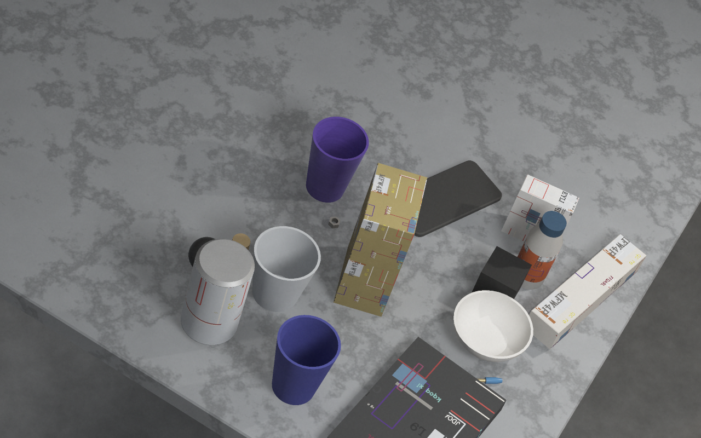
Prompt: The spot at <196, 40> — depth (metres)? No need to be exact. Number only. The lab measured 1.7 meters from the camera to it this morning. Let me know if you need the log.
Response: 1.7

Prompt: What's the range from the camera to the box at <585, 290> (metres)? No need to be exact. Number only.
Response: 1.6

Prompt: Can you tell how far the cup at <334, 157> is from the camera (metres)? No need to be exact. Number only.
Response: 1.6

